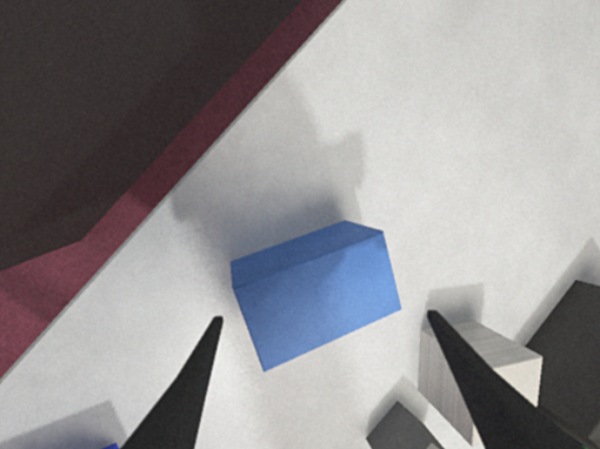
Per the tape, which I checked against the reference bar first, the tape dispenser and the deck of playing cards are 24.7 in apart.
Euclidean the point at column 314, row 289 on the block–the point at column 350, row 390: 4.9 in
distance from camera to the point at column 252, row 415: 7.6 in
